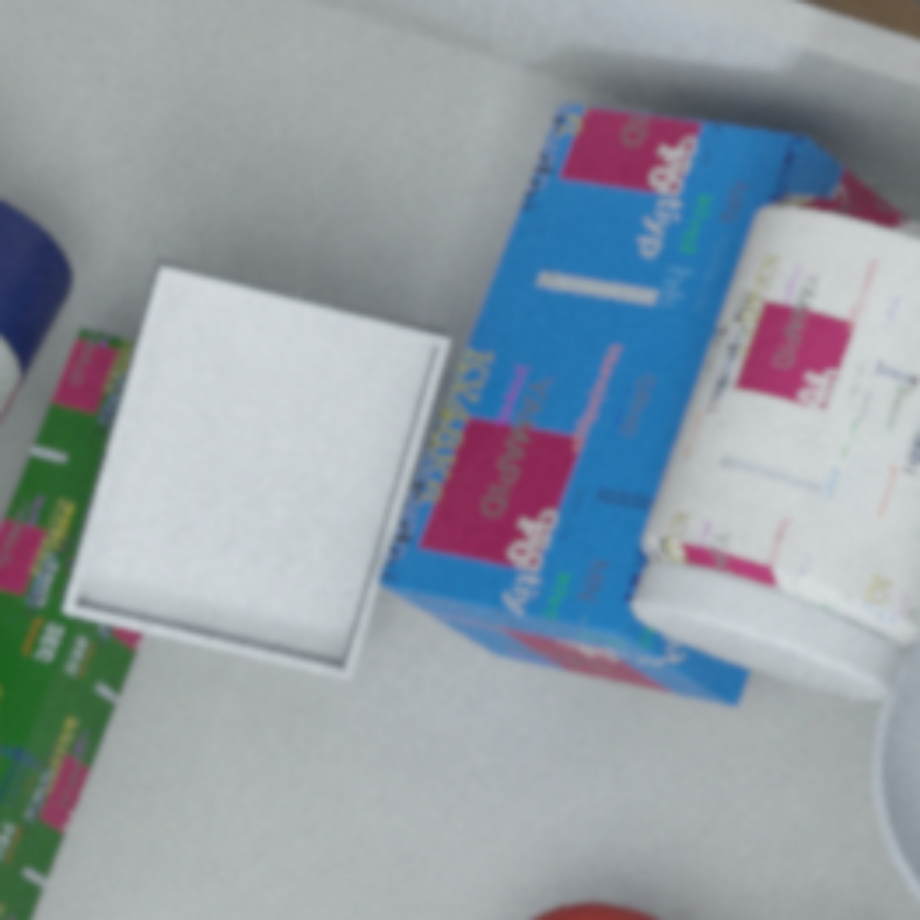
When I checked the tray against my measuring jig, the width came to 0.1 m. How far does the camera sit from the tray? 1.9 m.
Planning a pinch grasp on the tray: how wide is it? 0.1 m.
